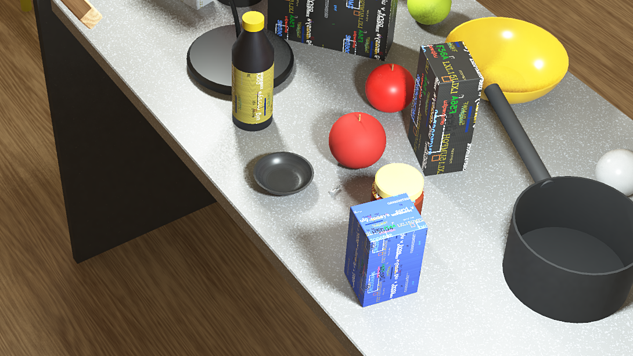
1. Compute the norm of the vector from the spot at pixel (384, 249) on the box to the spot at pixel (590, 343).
0.29 metres
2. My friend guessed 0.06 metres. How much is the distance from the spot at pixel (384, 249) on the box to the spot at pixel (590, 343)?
0.29 metres
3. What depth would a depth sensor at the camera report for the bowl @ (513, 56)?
1.79 metres
